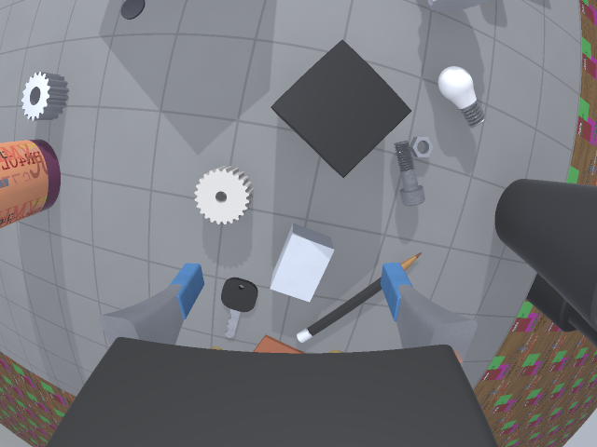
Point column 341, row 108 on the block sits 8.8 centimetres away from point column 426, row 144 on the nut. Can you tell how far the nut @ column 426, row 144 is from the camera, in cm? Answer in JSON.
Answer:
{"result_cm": 19.4}
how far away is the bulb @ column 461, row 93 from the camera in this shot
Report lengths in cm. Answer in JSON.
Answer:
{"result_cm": 16.5}
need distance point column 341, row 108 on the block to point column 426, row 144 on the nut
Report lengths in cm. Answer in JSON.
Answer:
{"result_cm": 8.8}
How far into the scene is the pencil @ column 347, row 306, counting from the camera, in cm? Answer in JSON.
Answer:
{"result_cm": 22.5}
